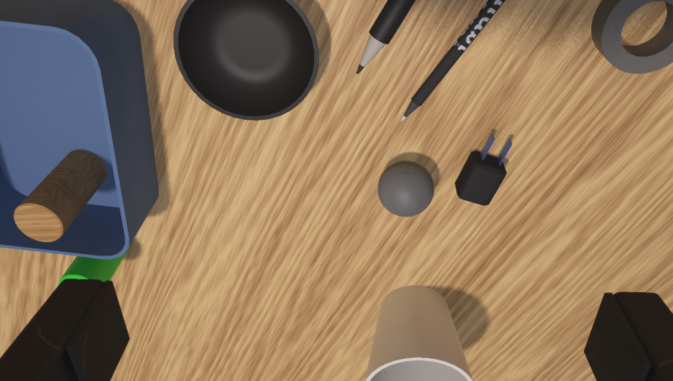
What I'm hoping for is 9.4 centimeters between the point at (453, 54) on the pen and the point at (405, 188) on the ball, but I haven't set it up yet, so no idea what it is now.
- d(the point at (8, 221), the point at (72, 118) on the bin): 9.6 centimeters.
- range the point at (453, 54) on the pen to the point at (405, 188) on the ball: 9.1 centimeters.
